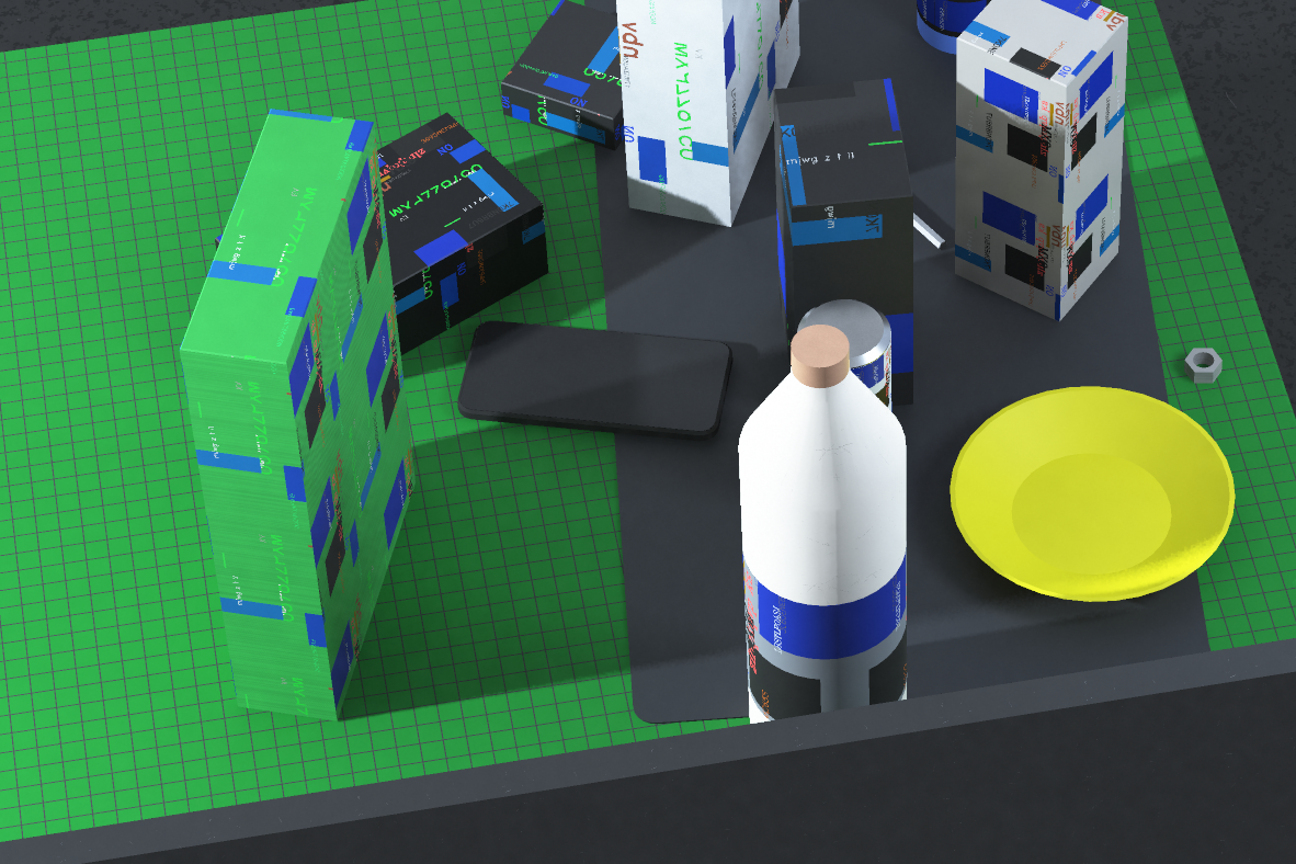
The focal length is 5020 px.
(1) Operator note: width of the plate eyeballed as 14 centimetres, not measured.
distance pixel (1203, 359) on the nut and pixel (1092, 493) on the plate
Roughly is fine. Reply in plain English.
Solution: Close to 13 centimetres.
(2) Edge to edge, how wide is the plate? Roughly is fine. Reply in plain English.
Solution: About 16 centimetres across.
